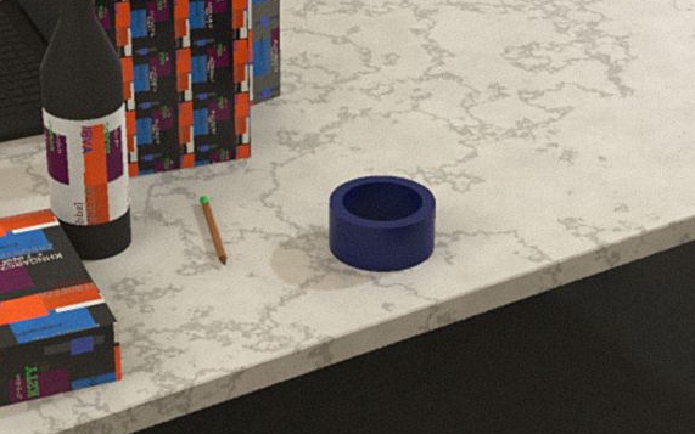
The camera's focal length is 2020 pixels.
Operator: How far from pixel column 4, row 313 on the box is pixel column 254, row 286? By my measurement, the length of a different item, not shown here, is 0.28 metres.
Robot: around 0.26 metres
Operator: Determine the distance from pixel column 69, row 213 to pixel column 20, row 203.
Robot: around 0.14 metres
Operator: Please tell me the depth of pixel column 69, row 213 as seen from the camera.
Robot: around 1.88 metres
